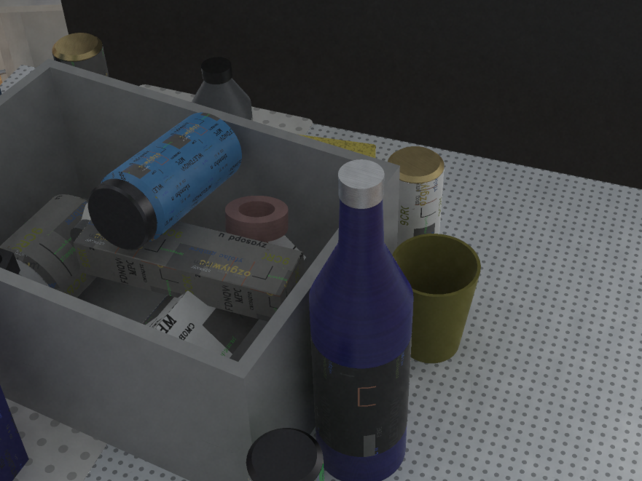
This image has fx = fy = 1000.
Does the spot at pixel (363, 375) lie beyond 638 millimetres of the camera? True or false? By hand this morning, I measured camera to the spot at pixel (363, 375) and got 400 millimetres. false
